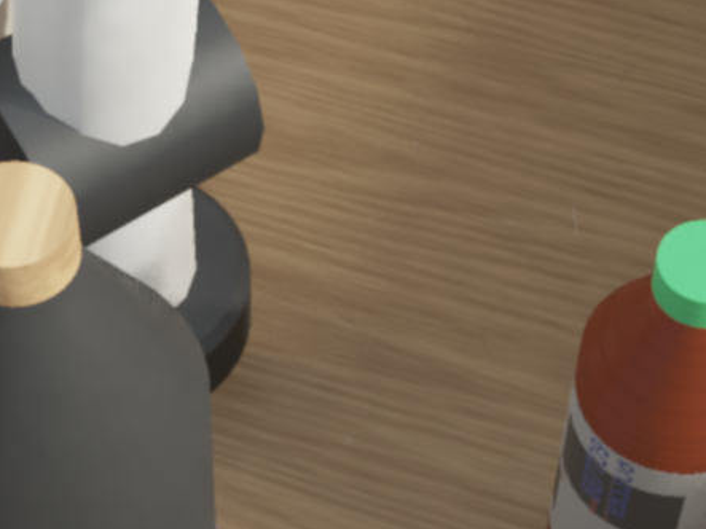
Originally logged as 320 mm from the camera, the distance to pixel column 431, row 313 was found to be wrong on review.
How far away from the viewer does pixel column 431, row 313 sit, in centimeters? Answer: ~93.4 centimetres
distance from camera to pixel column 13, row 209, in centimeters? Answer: ~57 centimetres
